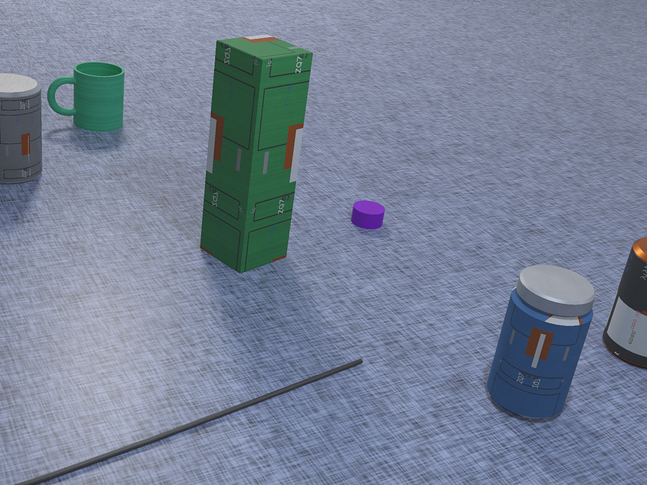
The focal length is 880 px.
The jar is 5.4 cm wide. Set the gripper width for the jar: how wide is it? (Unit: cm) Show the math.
Physical size = 5.4 cm (given)
There's nothing to calculate: the width is 5.4 cm.
